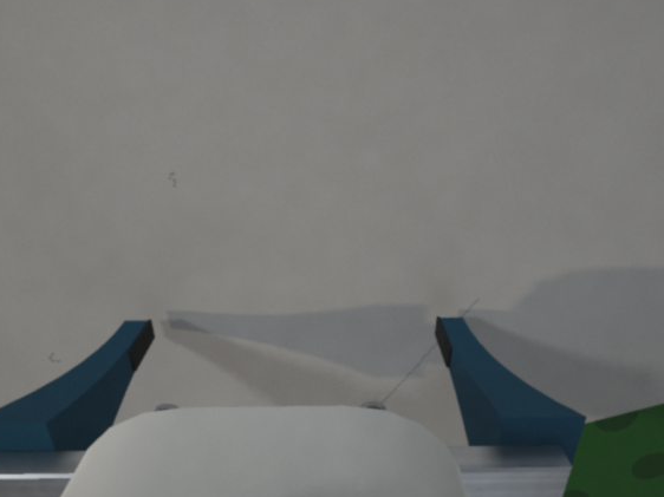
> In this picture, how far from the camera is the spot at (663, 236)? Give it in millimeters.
130 mm.
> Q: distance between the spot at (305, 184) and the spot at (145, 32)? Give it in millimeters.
50 mm.
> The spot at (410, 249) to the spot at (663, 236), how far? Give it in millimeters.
69 mm.
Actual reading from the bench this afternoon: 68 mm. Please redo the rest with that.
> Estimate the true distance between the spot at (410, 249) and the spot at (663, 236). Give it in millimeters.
68 mm.
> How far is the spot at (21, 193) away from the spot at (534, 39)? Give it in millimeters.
129 mm.
